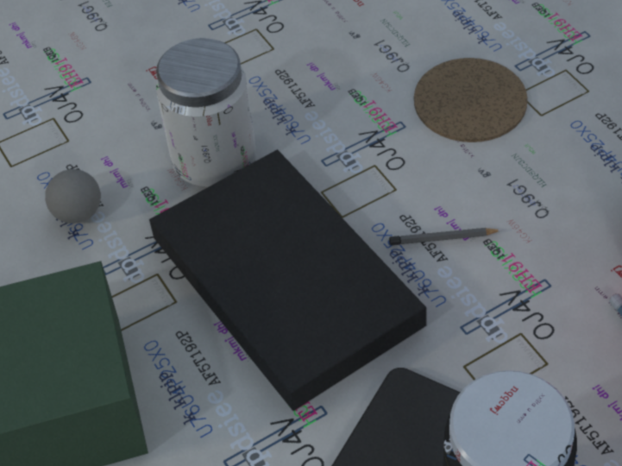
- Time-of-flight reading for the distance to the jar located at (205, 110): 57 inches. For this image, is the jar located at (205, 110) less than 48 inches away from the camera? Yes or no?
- No.
